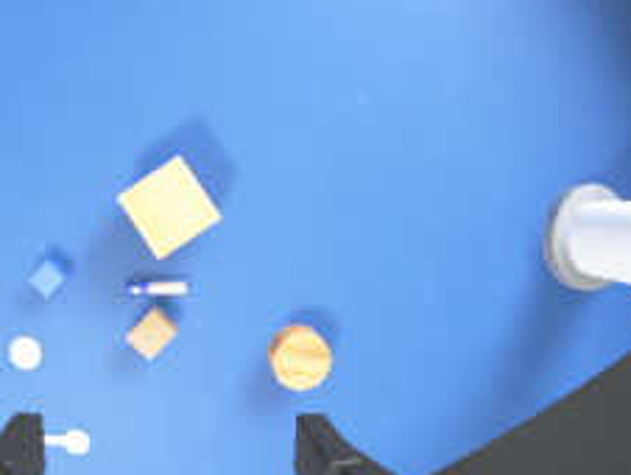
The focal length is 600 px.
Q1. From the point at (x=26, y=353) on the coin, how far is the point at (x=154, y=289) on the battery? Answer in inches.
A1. approximately 5 in

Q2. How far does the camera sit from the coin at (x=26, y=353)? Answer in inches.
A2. approximately 16 in

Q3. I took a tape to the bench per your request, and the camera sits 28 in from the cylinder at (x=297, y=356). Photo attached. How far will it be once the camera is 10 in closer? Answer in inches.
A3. 18 in

